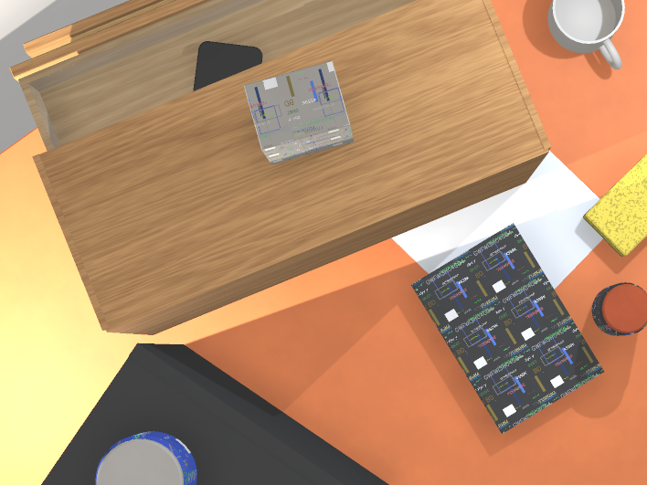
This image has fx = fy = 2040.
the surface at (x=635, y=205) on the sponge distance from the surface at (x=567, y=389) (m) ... 0.24
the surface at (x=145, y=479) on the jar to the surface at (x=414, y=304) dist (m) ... 0.64
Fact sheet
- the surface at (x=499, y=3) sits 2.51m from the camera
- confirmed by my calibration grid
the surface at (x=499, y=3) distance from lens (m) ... 2.51
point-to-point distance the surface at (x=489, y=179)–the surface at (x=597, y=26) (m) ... 0.43
